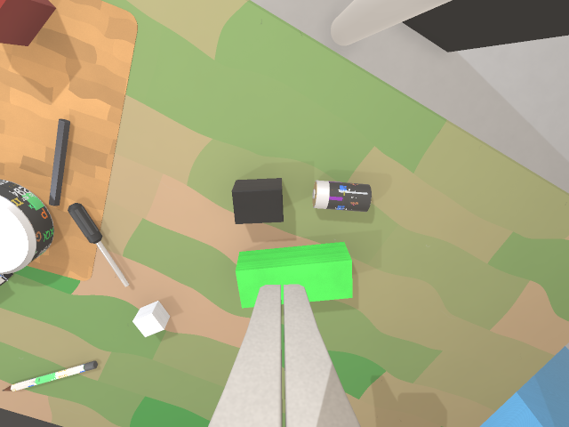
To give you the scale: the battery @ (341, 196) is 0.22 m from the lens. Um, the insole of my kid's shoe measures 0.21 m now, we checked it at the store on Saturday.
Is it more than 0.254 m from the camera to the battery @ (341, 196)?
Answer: No
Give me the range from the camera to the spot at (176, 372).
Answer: 0.299 m
